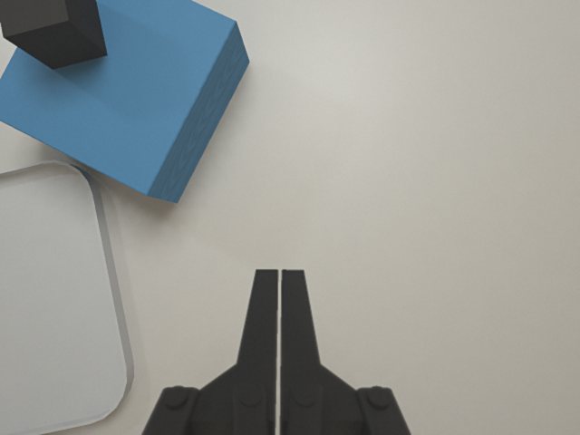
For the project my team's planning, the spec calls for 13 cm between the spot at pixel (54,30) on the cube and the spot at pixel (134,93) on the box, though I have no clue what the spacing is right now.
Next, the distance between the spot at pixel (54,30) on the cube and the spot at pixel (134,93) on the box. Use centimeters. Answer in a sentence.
Between the spot at pixel (54,30) on the cube and the spot at pixel (134,93) on the box, the distance is 5 centimetres.
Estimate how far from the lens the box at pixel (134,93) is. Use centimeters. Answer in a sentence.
The box at pixel (134,93) has a depth from the camera of 22.6 centimetres.
